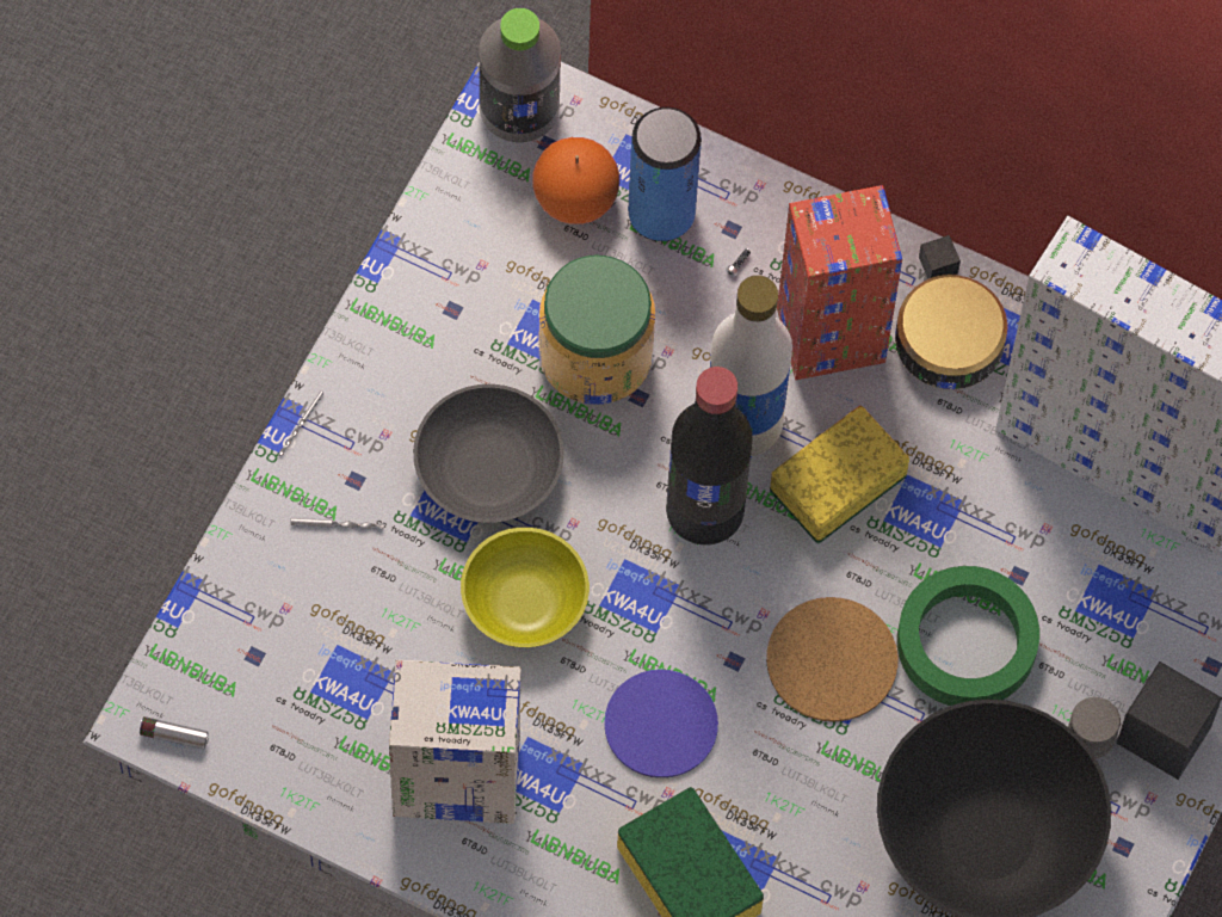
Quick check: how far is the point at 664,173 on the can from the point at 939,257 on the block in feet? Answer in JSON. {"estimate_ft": 0.8}
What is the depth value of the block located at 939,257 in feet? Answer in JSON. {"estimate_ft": 13.3}
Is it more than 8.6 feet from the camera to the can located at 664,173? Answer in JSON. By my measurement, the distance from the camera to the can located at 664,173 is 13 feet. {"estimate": true}
